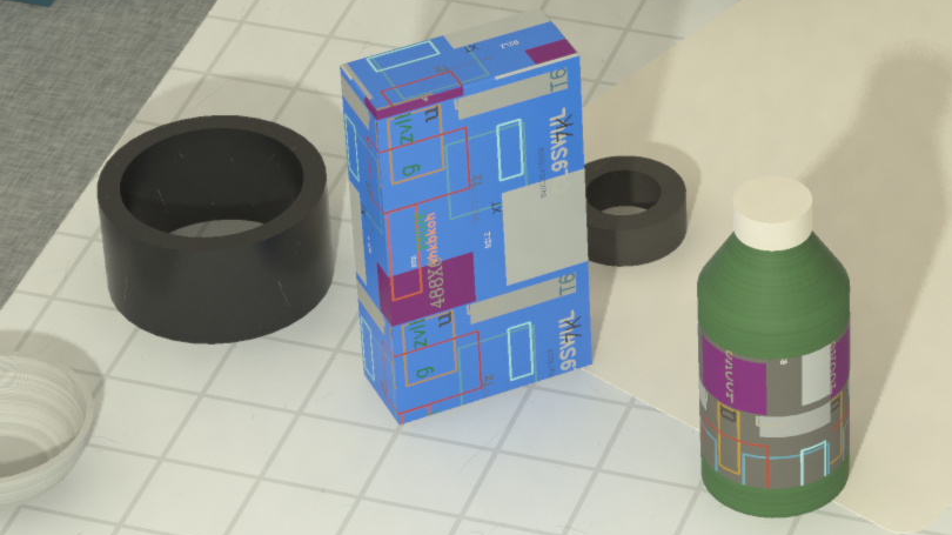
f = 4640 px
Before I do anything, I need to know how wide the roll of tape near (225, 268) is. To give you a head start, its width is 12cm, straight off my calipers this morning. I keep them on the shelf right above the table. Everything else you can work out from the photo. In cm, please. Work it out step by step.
True size ≈ 12.0 cm (your figure)
There's nothing to calculate: the width is 12.0 cm.
